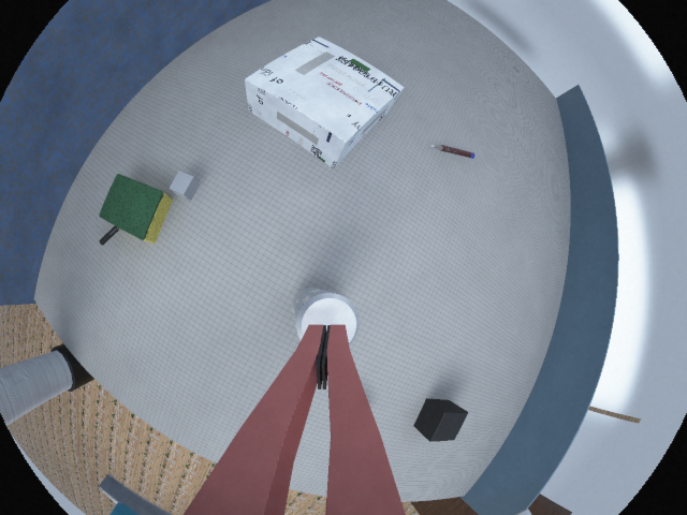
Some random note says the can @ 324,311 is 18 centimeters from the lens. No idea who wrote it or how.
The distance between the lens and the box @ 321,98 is 26.2 centimeters.
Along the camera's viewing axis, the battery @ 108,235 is 23.2 centimeters out.
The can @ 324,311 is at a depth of 18.3 centimeters.
